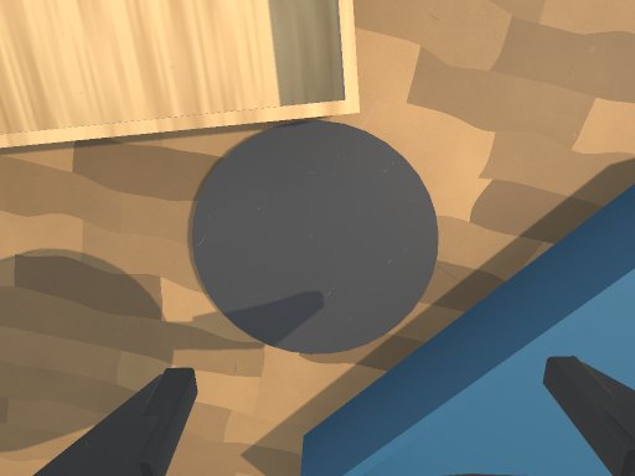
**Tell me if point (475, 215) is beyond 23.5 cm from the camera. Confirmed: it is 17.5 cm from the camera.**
No.

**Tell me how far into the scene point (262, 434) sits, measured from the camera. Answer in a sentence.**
The camera is 21.3 cm from point (262, 434).

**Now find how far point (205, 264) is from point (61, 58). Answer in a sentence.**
I get 9.4 cm.

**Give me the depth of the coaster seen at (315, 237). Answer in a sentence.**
That's 17.6 cm.

